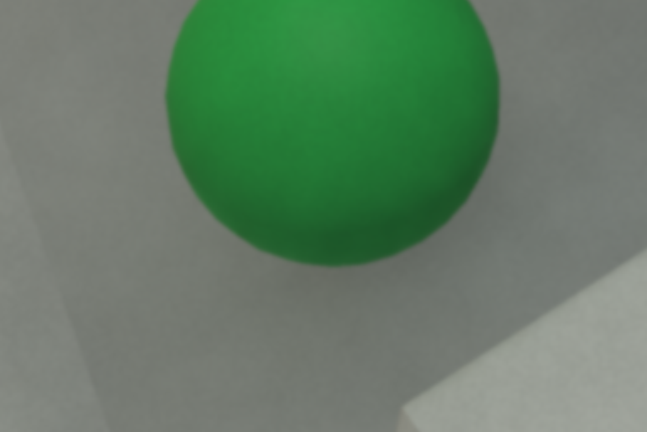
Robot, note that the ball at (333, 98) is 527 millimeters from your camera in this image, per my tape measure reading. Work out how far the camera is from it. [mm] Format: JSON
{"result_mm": 527}
